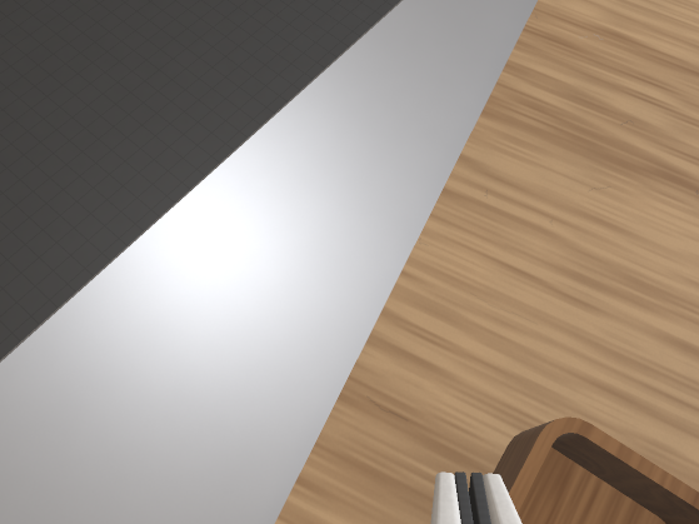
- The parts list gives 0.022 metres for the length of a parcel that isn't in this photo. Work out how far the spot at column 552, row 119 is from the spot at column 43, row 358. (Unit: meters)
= 0.232
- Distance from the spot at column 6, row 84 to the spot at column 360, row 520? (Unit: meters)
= 1.299
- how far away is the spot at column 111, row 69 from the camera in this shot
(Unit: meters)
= 1.202
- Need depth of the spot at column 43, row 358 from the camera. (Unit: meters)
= 0.213
